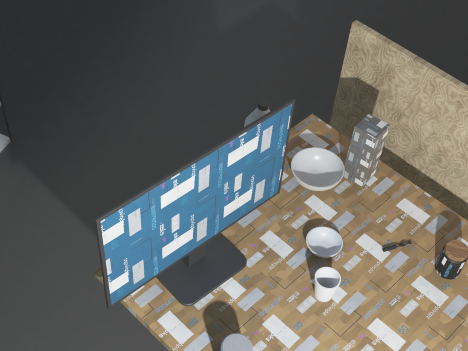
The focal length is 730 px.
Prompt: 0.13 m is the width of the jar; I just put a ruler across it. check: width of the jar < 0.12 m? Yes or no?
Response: no

